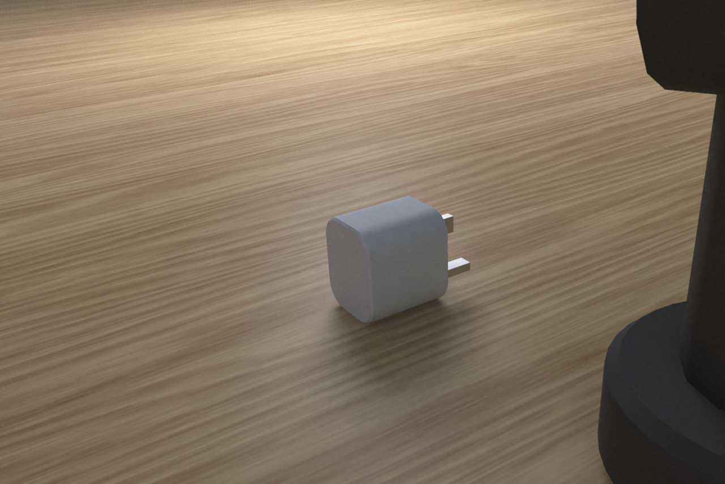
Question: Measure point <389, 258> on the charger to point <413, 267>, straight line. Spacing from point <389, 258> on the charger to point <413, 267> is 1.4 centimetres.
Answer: 1.4 centimetres

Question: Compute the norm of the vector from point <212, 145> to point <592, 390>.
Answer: approximately 40.1 centimetres

